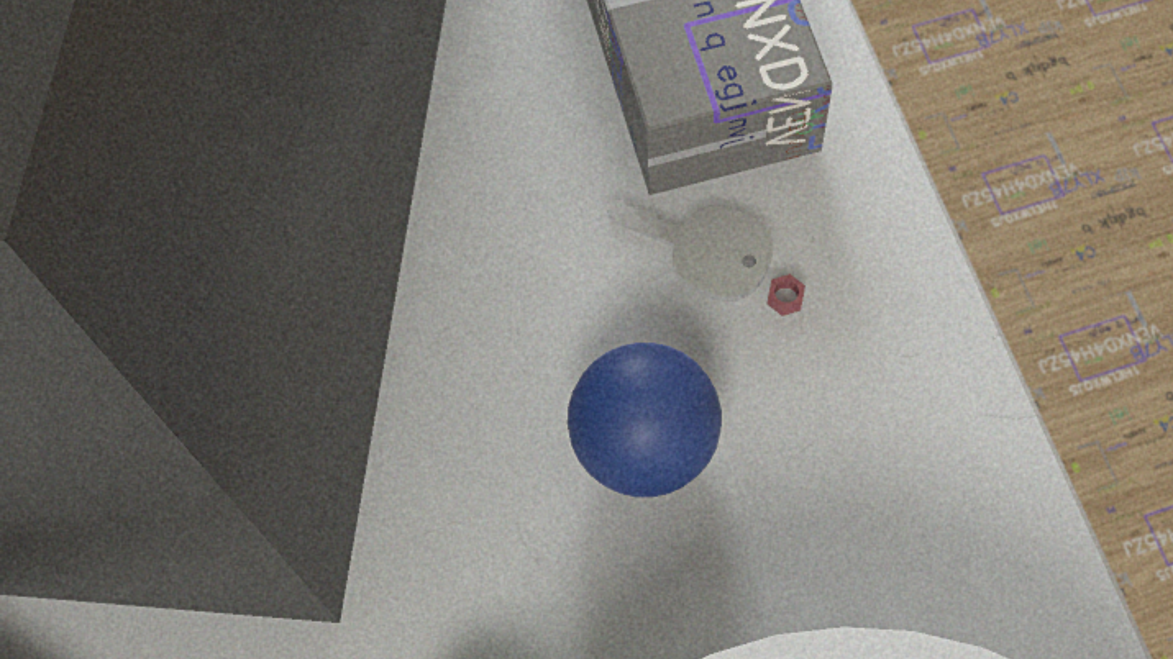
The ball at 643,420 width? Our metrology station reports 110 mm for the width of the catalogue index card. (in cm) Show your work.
Distance ≈ 39.1 cm
Endpoints: (568, 420), (721, 420)
Apparent span = 721 - 568 = 153 px
Focal length ≈ 1560 px
Actual span = distance * apparent span / focal length = 39.1 * 153 / 1560 = 3.8 cm
